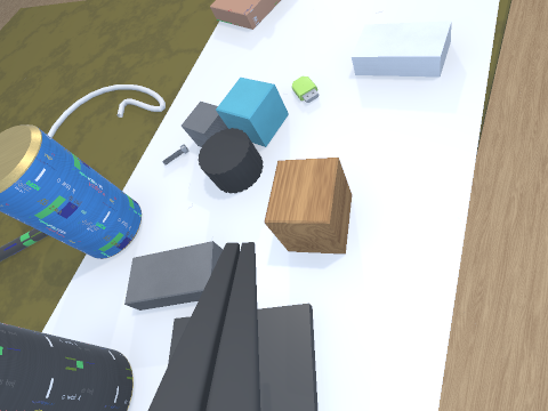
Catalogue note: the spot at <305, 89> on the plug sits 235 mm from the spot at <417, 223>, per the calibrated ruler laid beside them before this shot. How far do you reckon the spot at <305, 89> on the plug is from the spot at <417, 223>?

235 mm

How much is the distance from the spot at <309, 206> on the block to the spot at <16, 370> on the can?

252 mm

